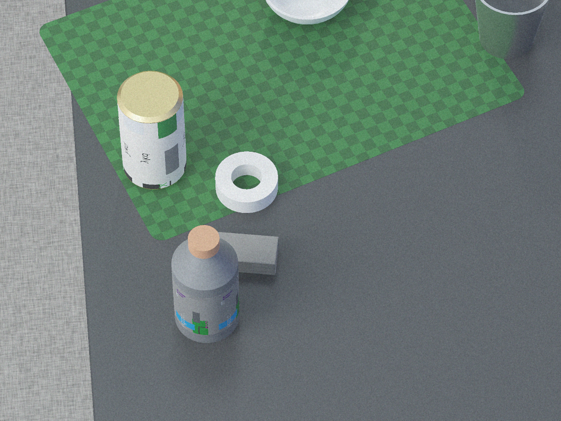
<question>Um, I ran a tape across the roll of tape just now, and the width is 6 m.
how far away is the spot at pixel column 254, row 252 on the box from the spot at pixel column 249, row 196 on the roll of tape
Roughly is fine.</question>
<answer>I'd say 7 centimeters.</answer>
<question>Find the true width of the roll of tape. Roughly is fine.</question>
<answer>I think there's been a mix-up: it looks like 6 centimeters, not 6 m.</answer>
